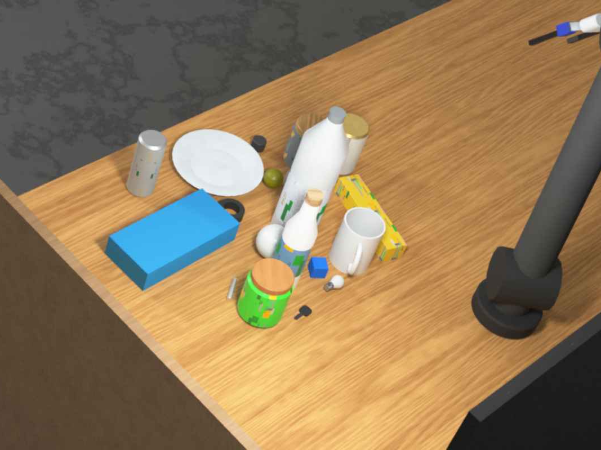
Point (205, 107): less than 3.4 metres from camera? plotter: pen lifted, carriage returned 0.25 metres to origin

no

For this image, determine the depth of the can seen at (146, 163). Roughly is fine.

2.6 metres

